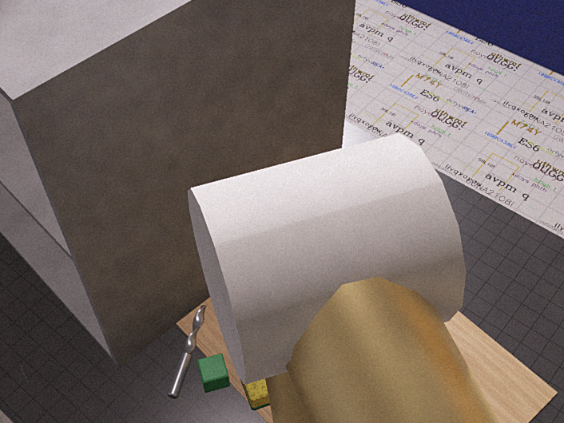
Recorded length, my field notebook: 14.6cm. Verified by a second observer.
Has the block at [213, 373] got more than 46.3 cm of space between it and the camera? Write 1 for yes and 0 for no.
1

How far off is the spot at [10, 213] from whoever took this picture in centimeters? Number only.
84.7

